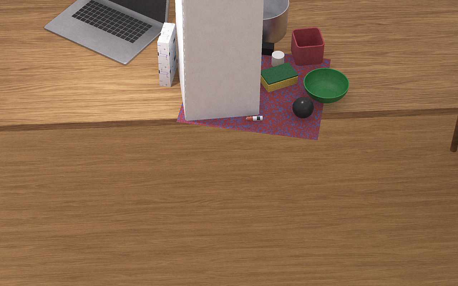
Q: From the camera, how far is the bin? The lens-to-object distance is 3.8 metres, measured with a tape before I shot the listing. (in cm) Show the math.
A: Depth = 380.0 cm, as given
So the depth is 380.0 cm.
